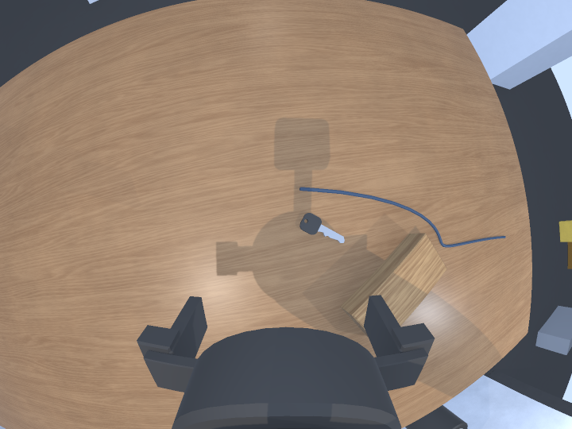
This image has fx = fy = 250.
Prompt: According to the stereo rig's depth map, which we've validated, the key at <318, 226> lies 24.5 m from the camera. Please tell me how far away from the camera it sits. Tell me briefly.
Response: It looks closer to 24.5 cm, so I'd double-check that 24.5 m.

